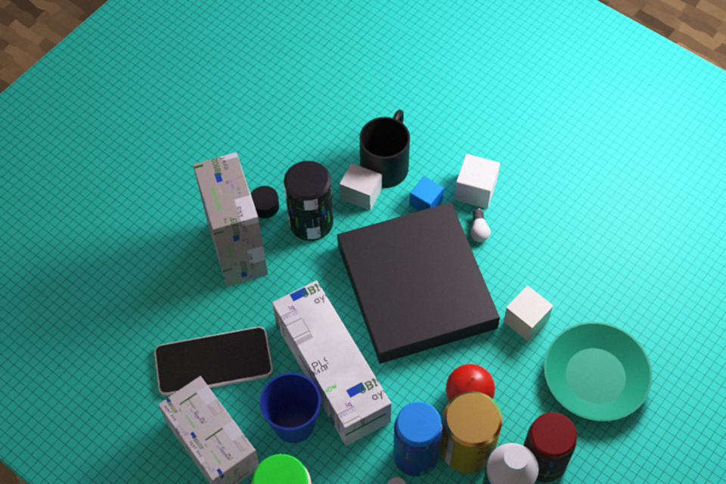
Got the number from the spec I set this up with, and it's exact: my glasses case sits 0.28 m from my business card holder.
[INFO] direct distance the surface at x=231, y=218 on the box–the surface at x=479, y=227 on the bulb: 0.37 m
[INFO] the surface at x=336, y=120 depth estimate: 1.79 m
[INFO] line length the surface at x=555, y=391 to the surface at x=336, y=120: 0.55 m
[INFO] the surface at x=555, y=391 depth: 1.54 m
